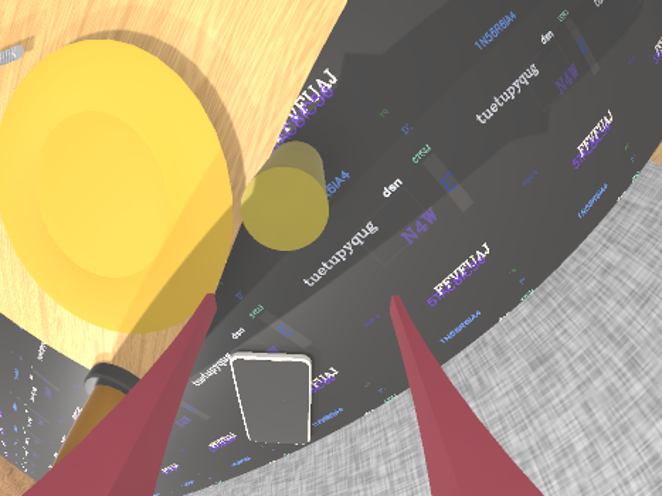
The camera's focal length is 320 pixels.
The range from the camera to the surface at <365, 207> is 8.3 in.
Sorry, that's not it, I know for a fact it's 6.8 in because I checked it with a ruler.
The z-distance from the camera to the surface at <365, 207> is 6.8 in.
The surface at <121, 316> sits 7.3 in from the camera.
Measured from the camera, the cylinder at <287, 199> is 3.9 in away.
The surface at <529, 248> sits 7.5 in from the camera.
